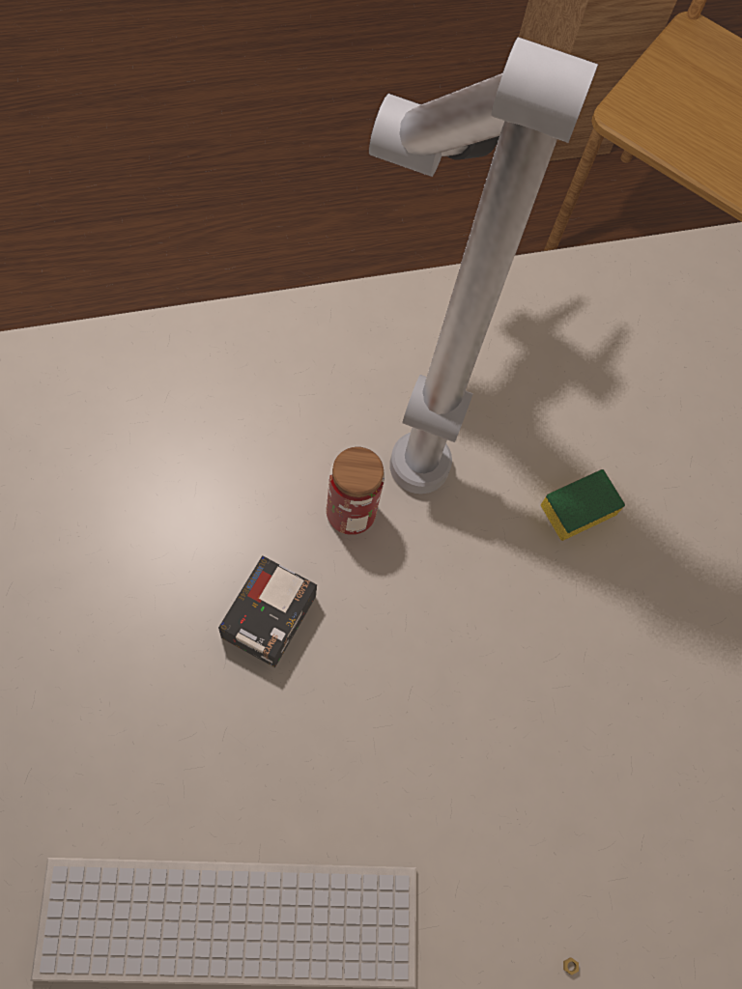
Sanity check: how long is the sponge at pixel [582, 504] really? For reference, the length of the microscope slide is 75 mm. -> 100 mm.
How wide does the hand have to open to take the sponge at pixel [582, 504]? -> 65 mm.
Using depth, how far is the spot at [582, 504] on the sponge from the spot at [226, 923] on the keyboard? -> 694 mm.
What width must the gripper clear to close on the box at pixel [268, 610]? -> 85 mm.
